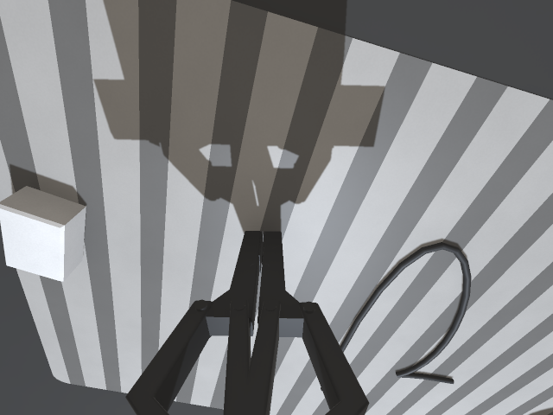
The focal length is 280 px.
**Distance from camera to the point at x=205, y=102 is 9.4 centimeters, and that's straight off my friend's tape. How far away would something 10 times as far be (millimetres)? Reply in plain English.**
It works out to 940 millimeters.

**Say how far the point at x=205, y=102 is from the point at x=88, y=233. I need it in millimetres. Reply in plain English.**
The point at x=205, y=102 and the point at x=88, y=233 are 83 millimeters apart.

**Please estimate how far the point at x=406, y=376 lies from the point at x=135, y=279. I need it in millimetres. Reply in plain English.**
The straight-line distance between the point at x=406, y=376 and the point at x=135, y=279 is 168 millimeters.

